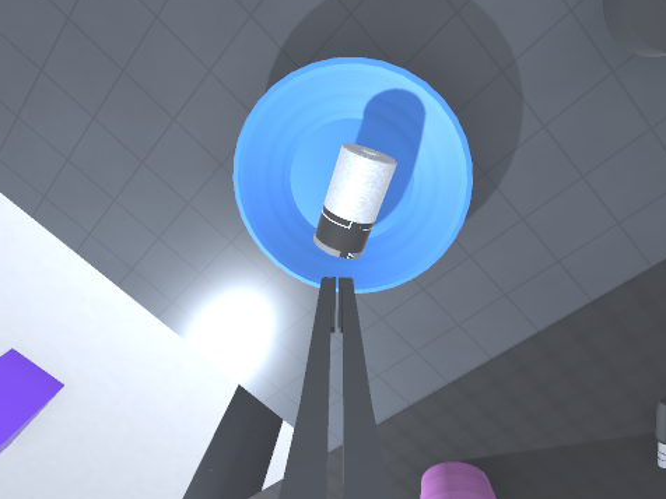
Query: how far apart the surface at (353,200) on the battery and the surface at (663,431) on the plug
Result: About 29.8cm.
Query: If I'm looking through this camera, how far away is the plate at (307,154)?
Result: About 23cm.
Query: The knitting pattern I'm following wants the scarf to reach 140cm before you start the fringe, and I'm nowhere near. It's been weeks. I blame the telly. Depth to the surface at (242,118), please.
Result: About 23cm.
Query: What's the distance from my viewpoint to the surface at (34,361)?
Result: About 156.5cm.
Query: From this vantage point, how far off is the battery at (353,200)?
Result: About 20.3cm.
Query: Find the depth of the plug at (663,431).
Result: About 27.5cm.
